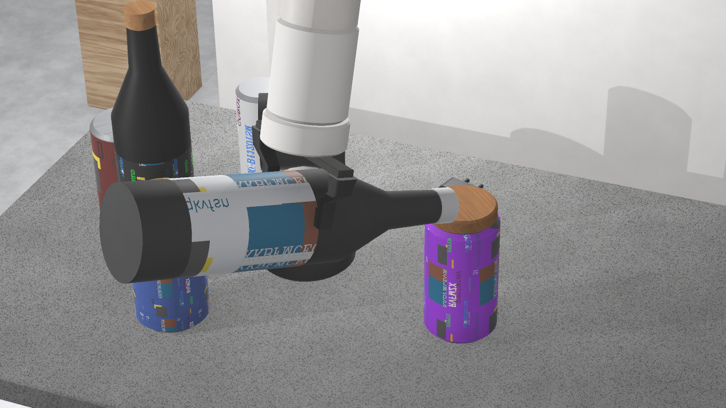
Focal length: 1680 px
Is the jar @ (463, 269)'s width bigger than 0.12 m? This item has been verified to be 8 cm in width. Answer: No
